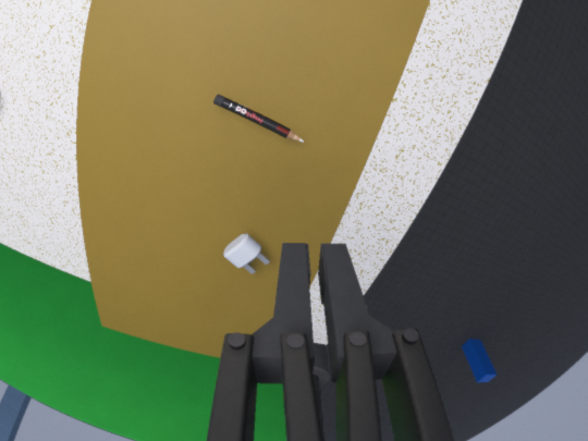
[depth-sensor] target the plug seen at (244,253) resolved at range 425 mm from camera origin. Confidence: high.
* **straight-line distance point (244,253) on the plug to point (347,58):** 299 mm
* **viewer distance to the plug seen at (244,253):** 425 mm
